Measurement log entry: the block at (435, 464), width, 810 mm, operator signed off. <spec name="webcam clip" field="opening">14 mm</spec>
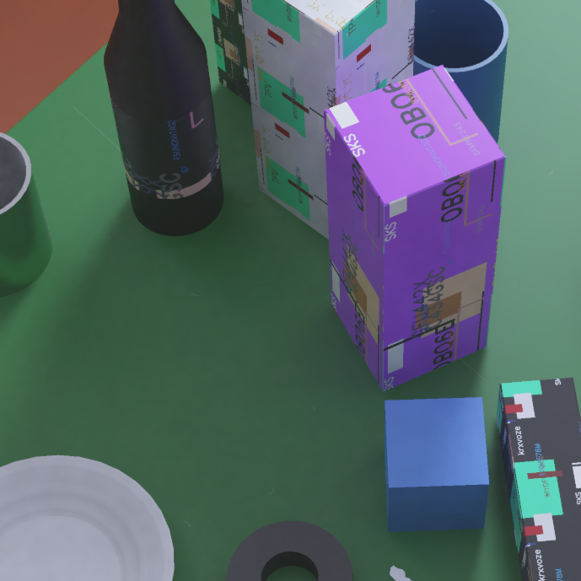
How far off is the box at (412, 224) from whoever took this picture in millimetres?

That's 916 mm.

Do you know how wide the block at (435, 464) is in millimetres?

I think there's been a mix-up: it looks like 56 mm, not 810 mm.

